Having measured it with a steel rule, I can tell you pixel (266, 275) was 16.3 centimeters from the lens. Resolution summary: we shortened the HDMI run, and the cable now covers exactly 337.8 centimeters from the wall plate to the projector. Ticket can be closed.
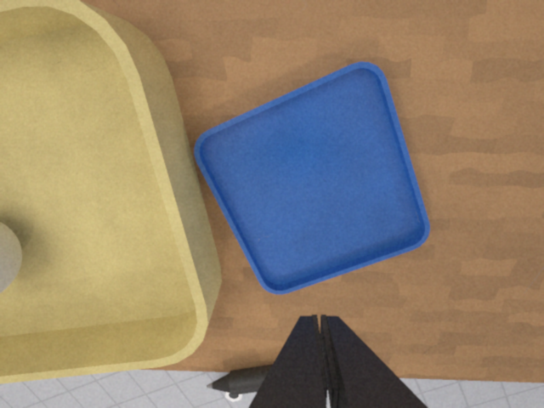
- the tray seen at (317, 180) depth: 14.5 centimeters
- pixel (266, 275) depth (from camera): 16.3 centimeters
